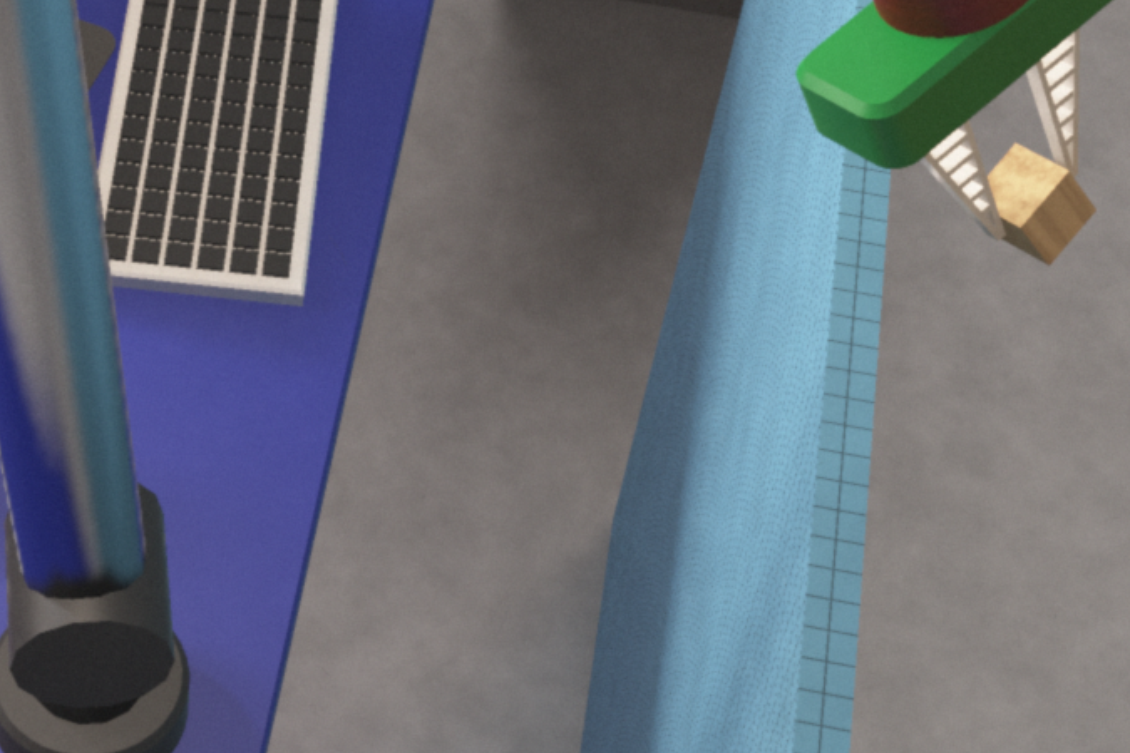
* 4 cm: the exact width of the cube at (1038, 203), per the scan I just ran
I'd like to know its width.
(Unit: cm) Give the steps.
True size = 4.0 cm (as stated)
Answer: 4.0 cm
